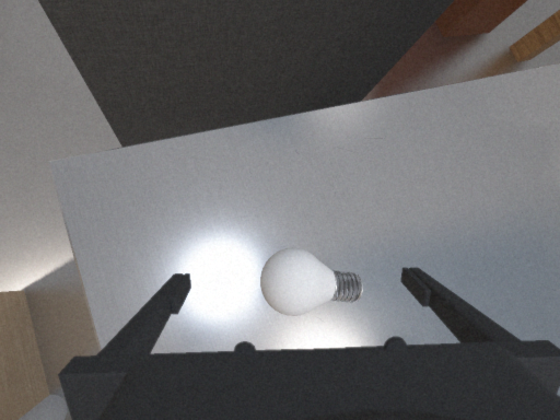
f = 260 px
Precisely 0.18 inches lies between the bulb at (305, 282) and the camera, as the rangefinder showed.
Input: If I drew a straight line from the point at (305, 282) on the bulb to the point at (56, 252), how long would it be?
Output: 34.3 inches
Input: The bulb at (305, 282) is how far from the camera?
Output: That 0.18 inches doesn't fit this picture. I'd estimate 7.5 inches.
